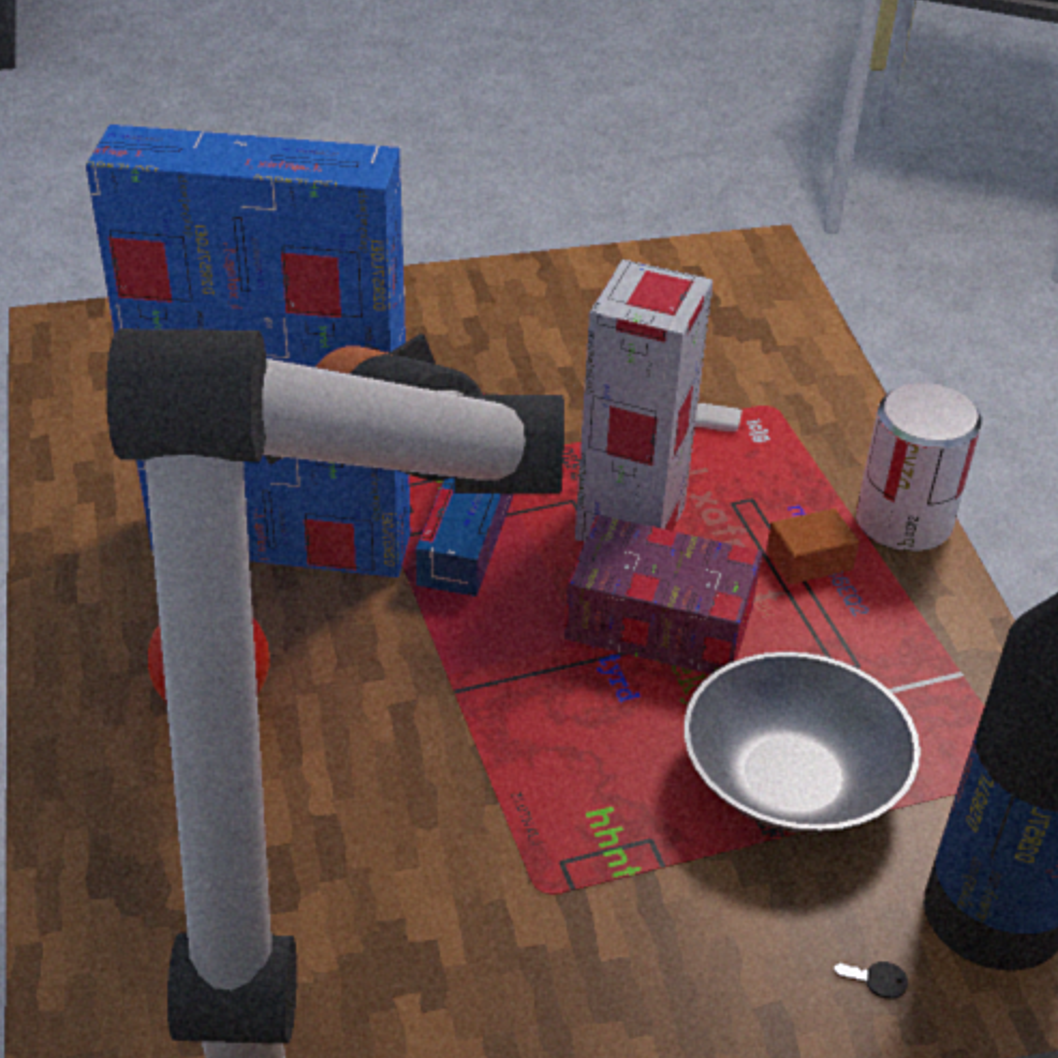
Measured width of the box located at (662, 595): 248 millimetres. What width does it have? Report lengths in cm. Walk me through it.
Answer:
Physical size ≈ 24.8 cm (as stated)
Answer: 24.8 cm
